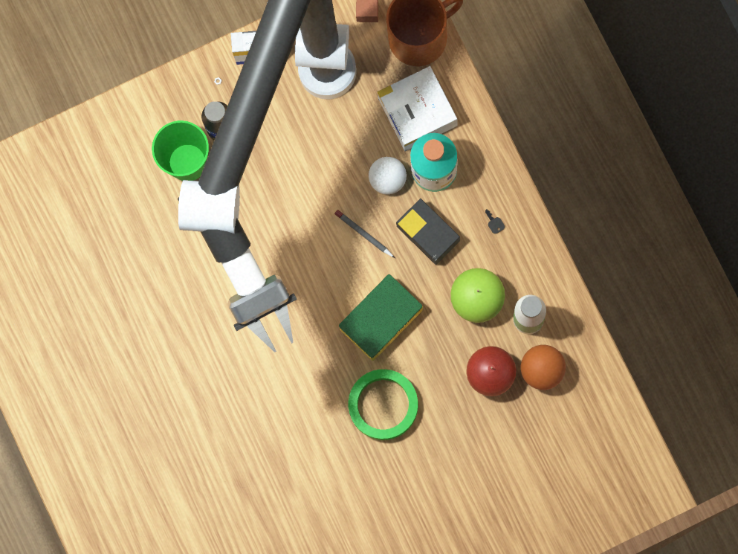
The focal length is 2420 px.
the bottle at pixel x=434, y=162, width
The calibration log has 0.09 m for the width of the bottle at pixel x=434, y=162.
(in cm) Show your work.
Real size = 9.0 cm, as given
Answer: 9.0 cm
